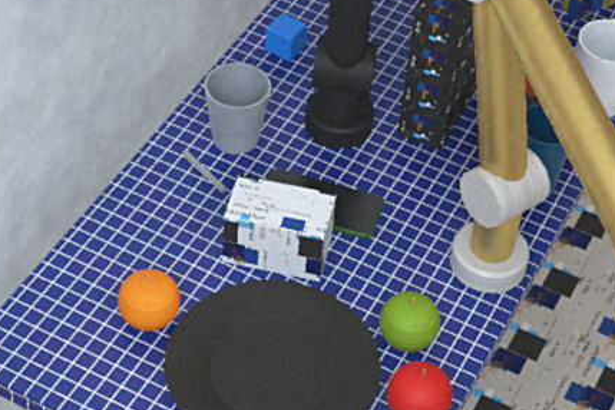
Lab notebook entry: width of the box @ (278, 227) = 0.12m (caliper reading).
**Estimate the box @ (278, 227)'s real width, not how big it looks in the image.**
0.12m

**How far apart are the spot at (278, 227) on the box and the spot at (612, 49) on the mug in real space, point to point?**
About 0.55m

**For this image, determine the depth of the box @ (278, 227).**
About 1.72m

